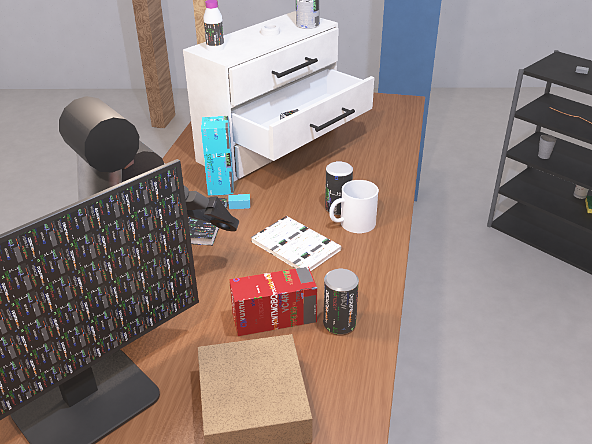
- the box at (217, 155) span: 8.1 inches
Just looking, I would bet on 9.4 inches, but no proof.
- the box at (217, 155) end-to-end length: 8.1 inches
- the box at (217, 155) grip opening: 2.6 inches
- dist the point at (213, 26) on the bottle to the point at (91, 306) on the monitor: 33.1 inches
